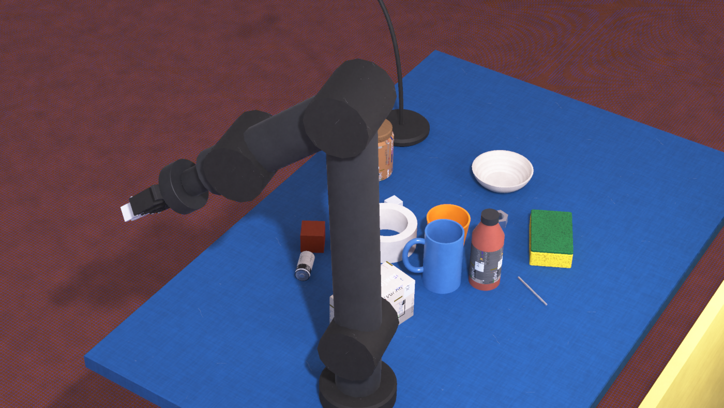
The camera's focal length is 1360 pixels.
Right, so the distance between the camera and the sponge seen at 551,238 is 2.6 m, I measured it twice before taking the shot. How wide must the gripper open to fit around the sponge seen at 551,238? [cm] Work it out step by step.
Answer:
Distance ≈ 260.0 cm (as stated)
Opposite edges: (529, 237), (572, 240)
Size in the image = √((572 − 529)² + (240 − 237)²) = 43 px
Real size = distance × size in the image ÷ focal length = 260.0 × 43 ÷ 1360 = 8.2 cm
